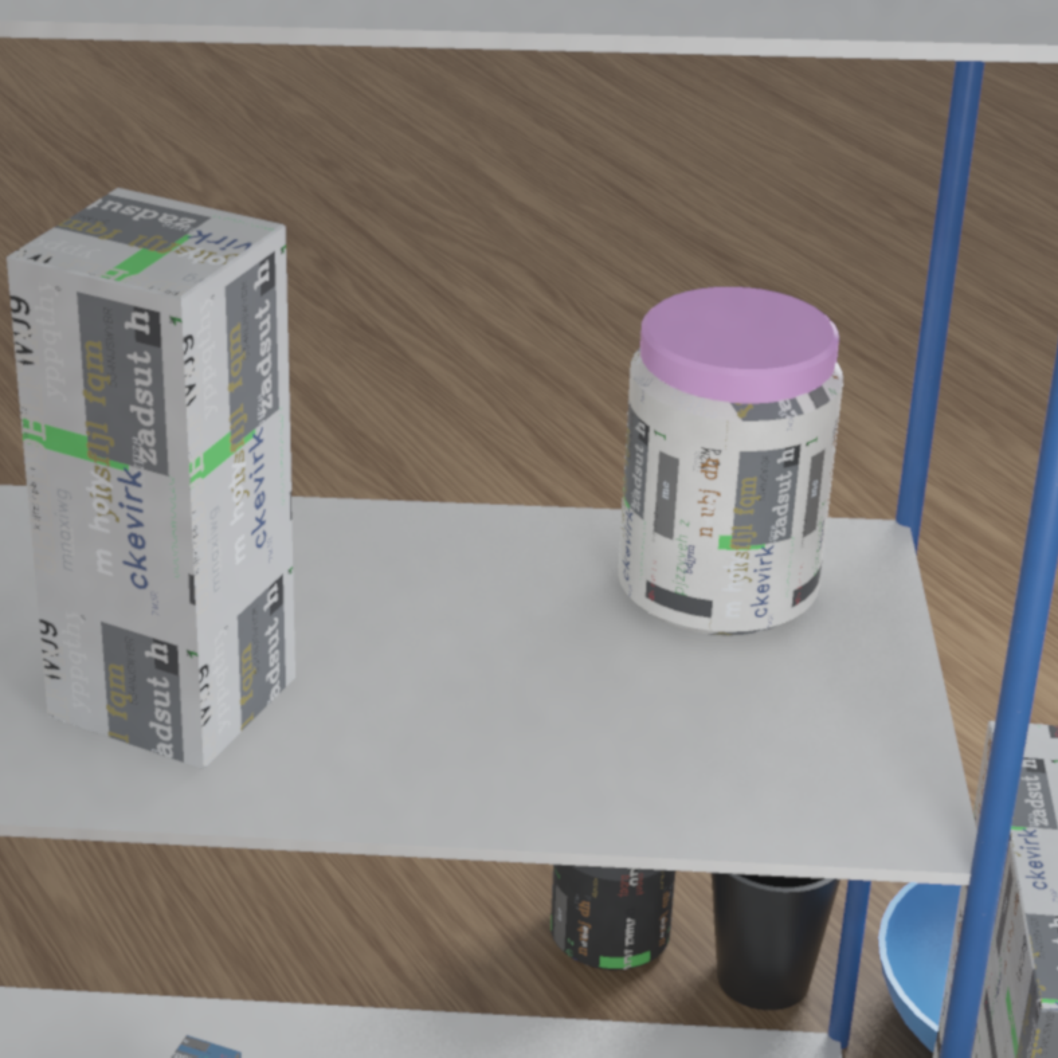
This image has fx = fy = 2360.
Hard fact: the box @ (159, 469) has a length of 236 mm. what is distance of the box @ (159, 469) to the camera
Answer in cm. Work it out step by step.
Real size ≈ 23.6 cm (from the question)
Edges: (145, 194), (157, 753)
Apparent size = √((157 − 145)² + (753 − 194)²) = 559 px
Distance from the camera = focal length × real size ÷ apparent size = 2360 × 23.6 ÷ 559 = 99.6 cm
